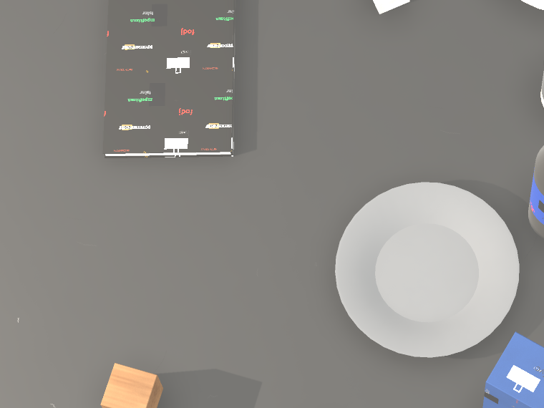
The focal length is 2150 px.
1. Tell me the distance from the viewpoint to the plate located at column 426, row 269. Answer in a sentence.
Seen from the camera, the plate located at column 426, row 269 lies at a depth of 213 cm.
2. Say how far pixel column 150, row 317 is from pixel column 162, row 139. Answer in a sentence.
The segment joining pixel column 150, row 317 and pixel column 162, row 139 has a length of 19 cm.
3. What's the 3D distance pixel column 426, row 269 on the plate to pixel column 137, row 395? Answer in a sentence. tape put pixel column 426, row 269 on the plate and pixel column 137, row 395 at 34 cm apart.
Pixel column 426, row 269 on the plate and pixel column 137, row 395 are 34 cm apart.
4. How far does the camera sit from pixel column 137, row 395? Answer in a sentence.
The camera sees pixel column 137, row 395 at a depth of 221 cm.
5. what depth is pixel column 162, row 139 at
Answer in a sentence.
The range from the camera to pixel column 162, row 139 is 235 cm.
